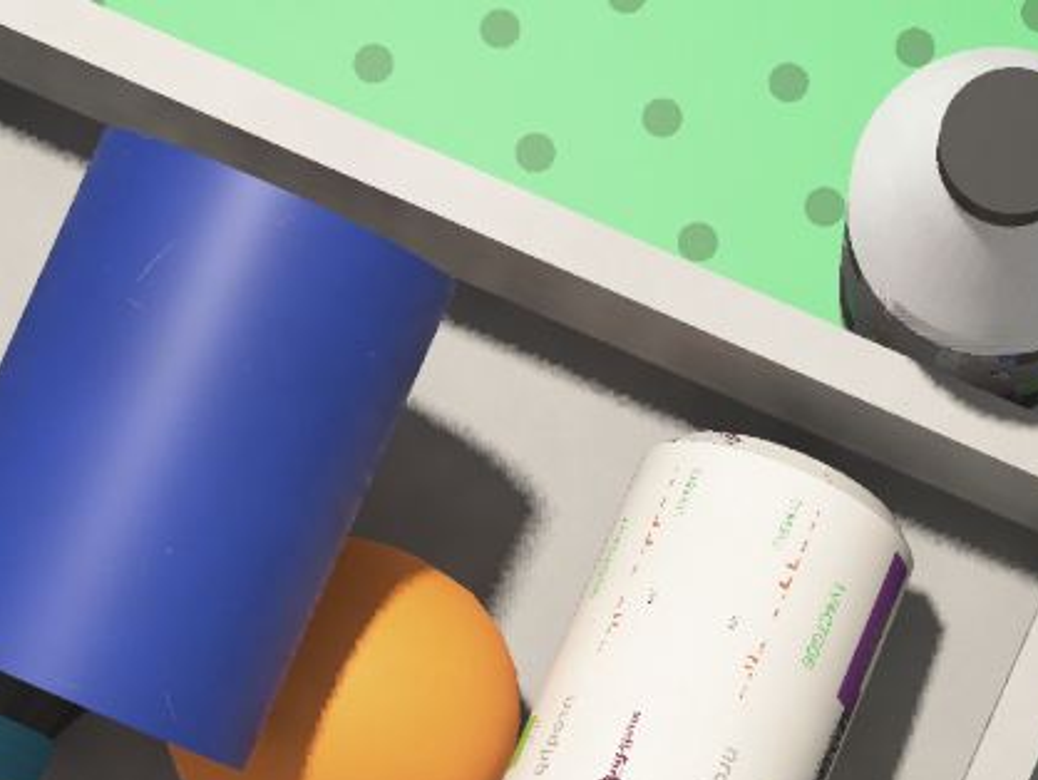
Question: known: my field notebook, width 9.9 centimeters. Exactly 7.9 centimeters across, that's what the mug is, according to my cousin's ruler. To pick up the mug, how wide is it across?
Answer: 7.9 centimeters

